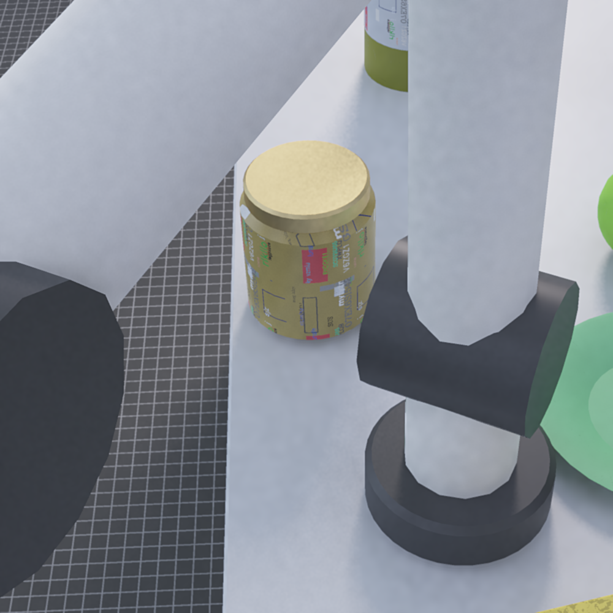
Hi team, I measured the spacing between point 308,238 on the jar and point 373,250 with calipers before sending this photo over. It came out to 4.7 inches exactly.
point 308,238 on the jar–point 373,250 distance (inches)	4.7
